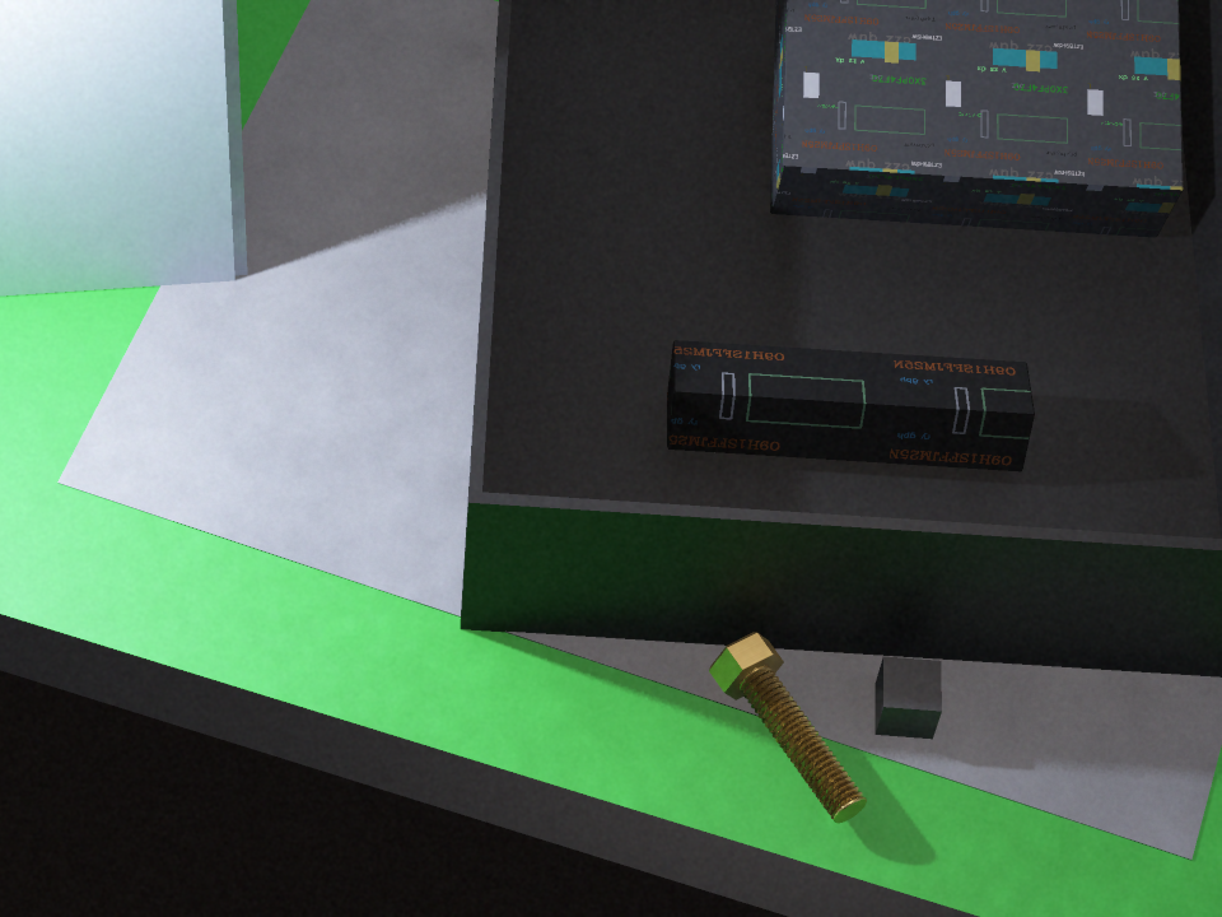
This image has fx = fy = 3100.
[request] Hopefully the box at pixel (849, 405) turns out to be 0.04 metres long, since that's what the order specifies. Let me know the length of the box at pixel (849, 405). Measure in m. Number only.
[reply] 0.19
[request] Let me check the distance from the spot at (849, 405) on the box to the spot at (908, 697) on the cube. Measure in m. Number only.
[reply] 0.16
